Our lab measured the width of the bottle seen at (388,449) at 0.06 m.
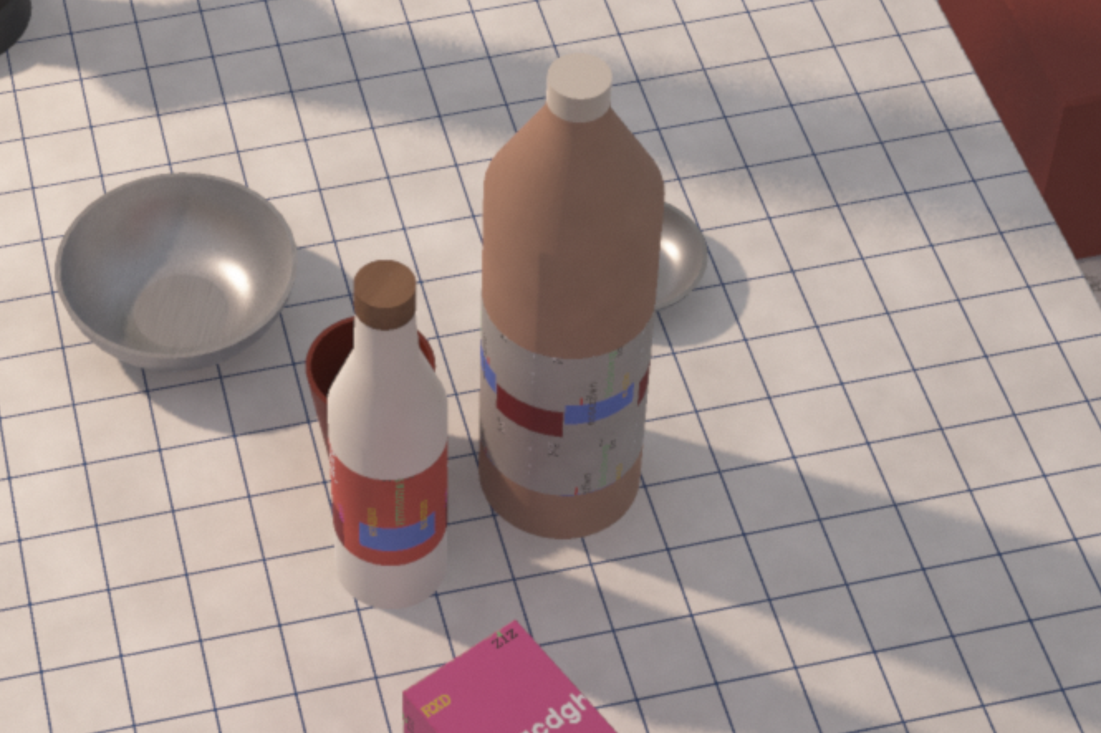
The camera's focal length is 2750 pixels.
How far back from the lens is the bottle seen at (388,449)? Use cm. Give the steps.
True size ≈ 6.0 cm (from the question)
Opposite edges: (330, 434), (446, 434)
Size in the image = 446 − 330 = 116 px
Depth = focal length × true size ÷ size in the image = 2750 × 6.0 ÷ 116 = 142.2 cm
